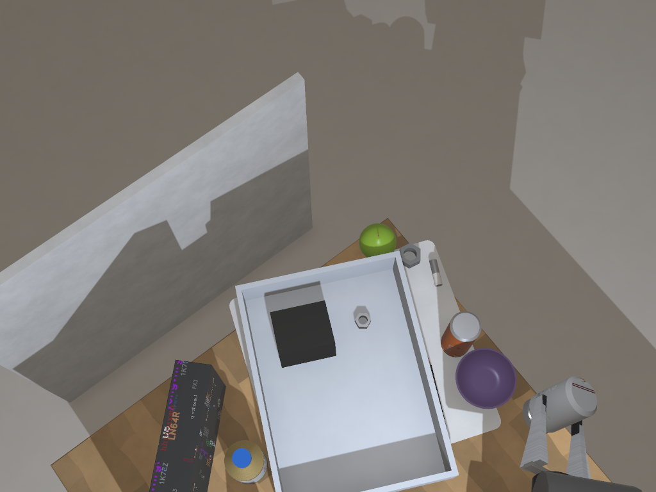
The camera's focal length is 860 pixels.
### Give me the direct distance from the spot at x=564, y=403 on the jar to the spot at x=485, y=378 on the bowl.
around 0.31 m

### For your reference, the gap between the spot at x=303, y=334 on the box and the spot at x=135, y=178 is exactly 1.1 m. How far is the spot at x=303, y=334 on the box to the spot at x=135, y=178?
1.1 m

